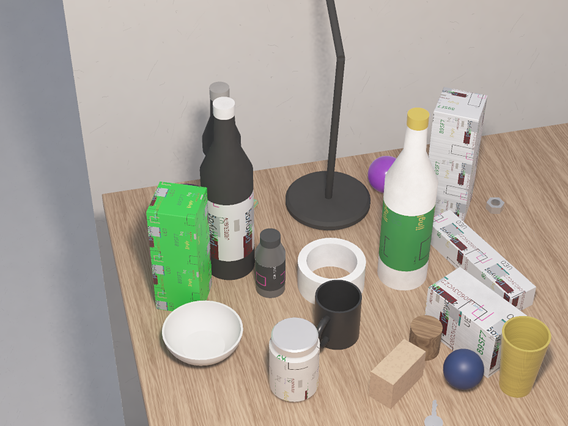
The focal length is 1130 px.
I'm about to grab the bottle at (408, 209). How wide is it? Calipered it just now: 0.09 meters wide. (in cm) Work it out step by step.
Actual span = 9.0 cm, as given
So the width is 9.0 cm.
